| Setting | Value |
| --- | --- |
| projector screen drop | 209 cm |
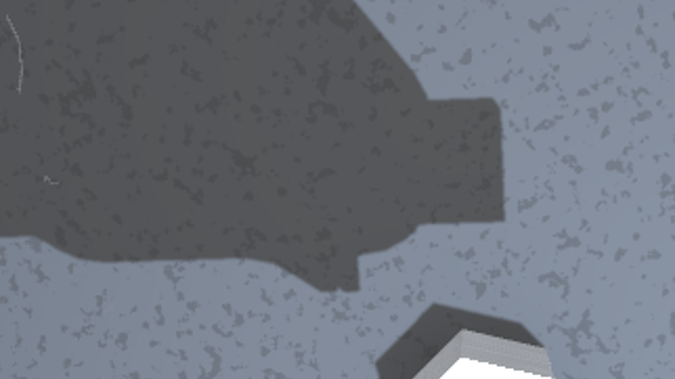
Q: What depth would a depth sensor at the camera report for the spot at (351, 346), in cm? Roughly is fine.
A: 19
